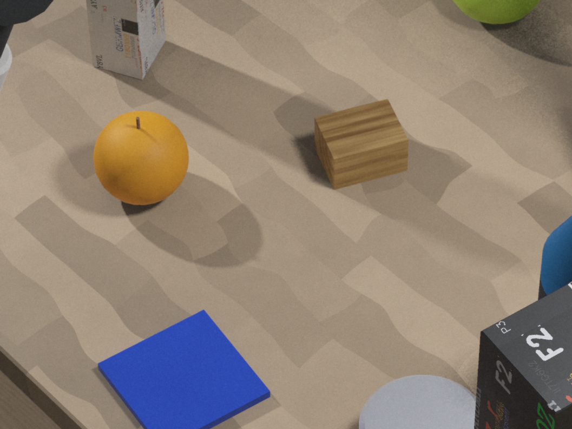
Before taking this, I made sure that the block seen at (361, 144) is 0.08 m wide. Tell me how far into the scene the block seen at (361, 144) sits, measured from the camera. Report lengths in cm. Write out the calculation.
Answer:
True span ≈ 8.0 cm (as stated)
Endpoints: (318, 155), (404, 132)
Span in pixels = √((404 - 318)² + (155 - 132)²) = 89 px
Focal length ≈ 2590 px
Depth = focal length · true span / span in pixels = 2590 · 8.0 / 89 = 232.8 cm
